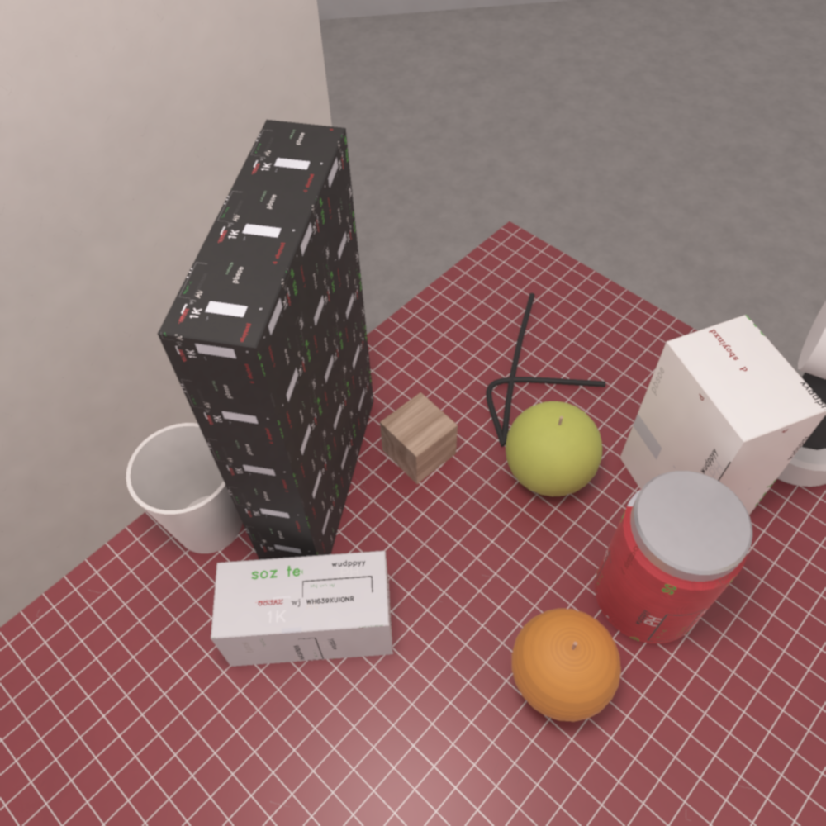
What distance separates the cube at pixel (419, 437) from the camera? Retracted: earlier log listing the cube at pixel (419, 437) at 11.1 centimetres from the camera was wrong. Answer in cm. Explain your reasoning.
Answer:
Physical size ≈ 6.6 cm
Edges: (394, 412), (444, 462)
Size in pixels = √((444 - 394)² + (462 - 412)²) = 71 px
Focal length ≈ 760 px
Distance = focal length · physical size / size in pixels = 760 · 6.6 / 71 = 70.6 cm
